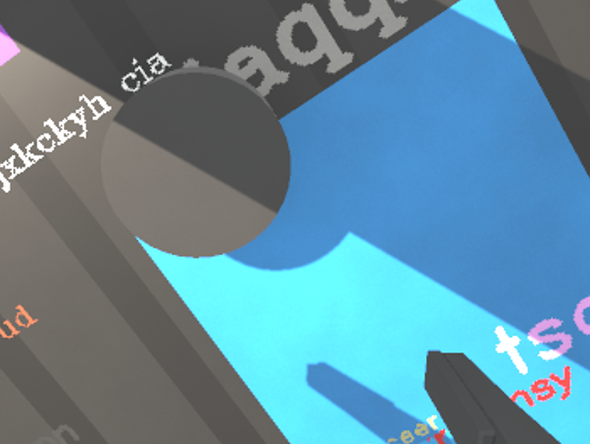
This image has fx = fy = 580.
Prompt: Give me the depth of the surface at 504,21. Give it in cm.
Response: 19.1

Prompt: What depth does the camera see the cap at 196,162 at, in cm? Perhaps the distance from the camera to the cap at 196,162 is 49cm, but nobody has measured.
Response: 16.6

